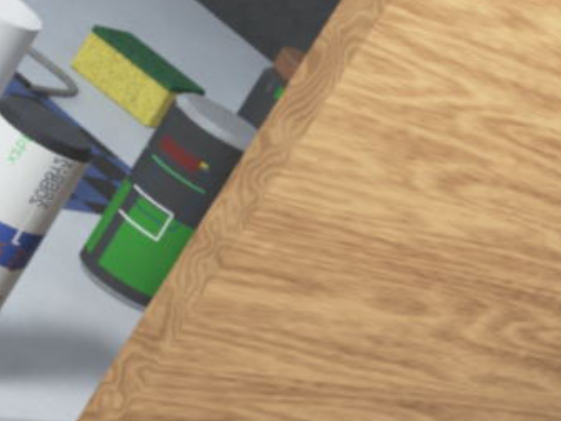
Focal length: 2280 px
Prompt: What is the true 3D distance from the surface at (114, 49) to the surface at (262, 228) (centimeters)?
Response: They're about 86.1 cm apart.

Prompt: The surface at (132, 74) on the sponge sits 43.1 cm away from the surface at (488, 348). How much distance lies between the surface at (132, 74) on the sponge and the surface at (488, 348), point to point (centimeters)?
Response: It comes to 43.1 cm.

